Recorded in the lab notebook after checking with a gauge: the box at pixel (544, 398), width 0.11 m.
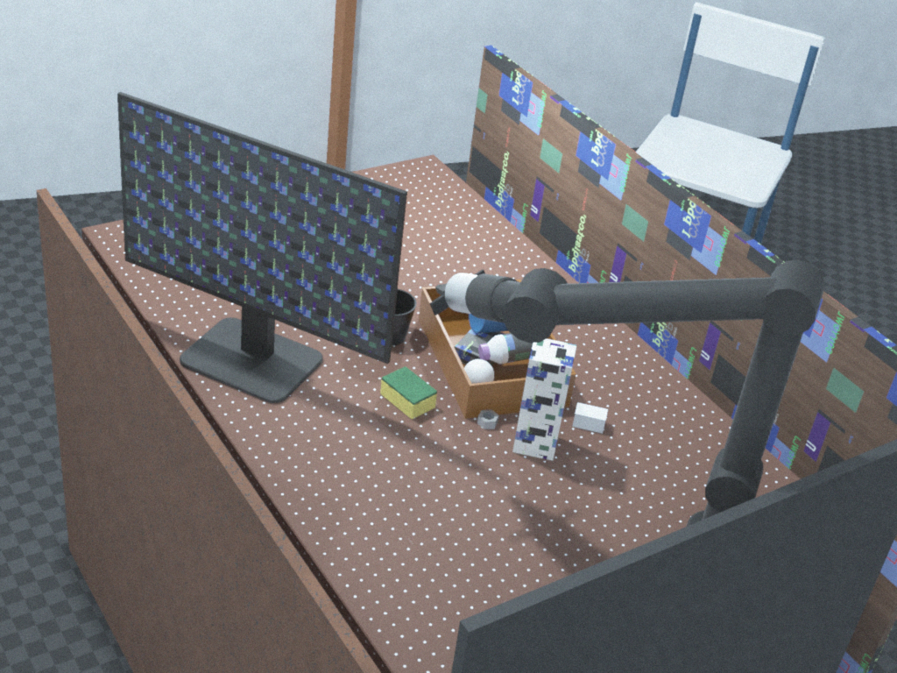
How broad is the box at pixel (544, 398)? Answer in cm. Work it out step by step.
Real size = 11.0 cm (given)
Answer: 11.0 cm
